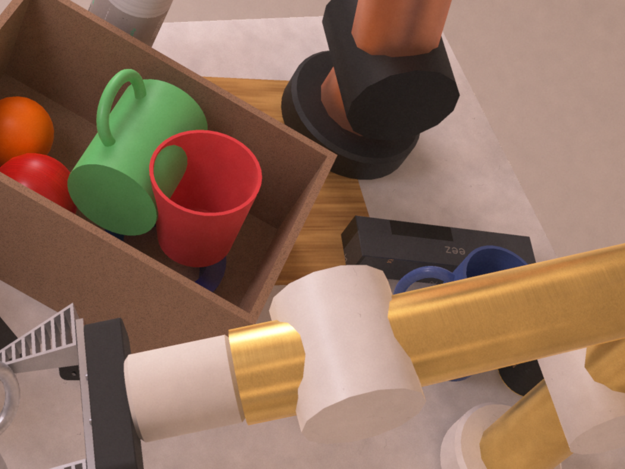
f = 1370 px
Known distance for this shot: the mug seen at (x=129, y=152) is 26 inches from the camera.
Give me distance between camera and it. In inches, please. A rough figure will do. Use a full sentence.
The range from the camera to the mug seen at (x=129, y=152) is 26 inches.

